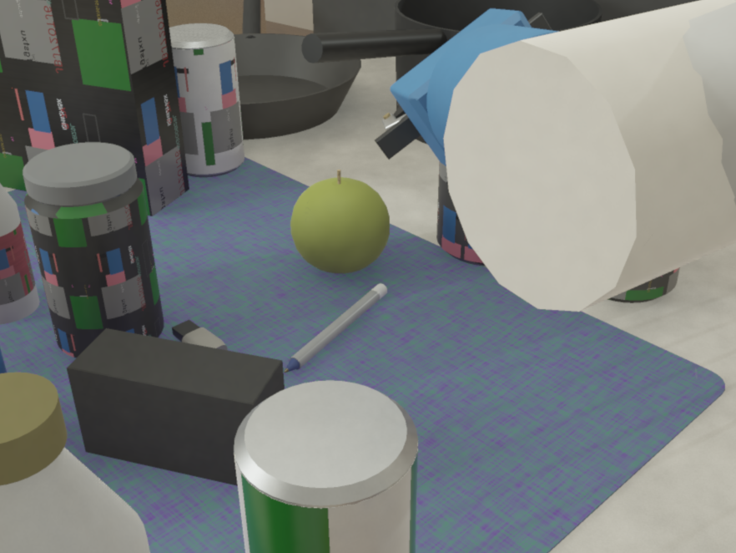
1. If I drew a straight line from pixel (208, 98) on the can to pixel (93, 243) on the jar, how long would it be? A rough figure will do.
~0.28 m
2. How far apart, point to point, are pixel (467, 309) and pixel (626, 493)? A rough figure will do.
~0.19 m
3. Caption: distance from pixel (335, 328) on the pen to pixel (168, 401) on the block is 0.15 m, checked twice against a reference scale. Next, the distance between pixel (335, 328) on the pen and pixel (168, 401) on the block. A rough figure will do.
0.15 m
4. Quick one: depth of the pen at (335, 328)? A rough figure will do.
~0.56 m
